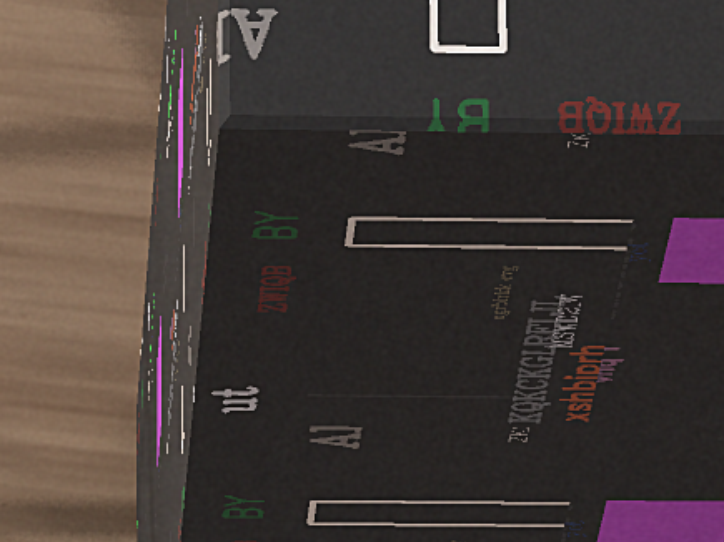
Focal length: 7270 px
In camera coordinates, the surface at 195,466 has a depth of 60 cm.
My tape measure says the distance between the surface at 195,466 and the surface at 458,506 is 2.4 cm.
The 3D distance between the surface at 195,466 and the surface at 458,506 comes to 2.4 cm.
